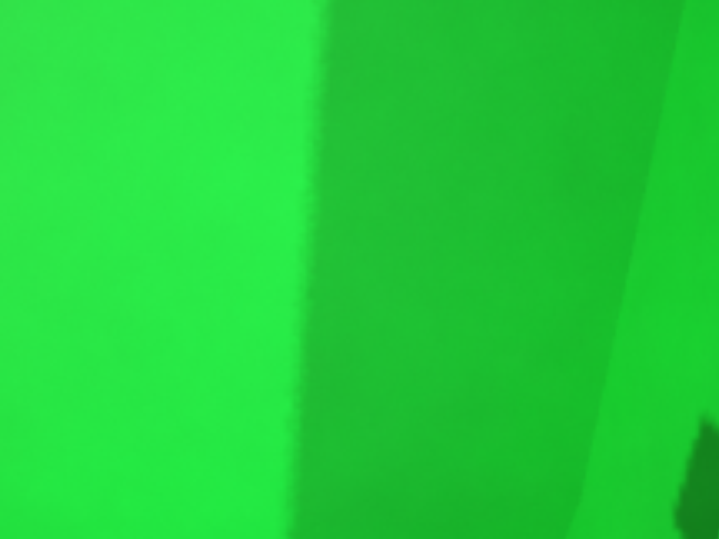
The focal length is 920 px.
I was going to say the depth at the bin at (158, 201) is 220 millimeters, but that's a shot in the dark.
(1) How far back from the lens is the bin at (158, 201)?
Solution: about 186 millimeters
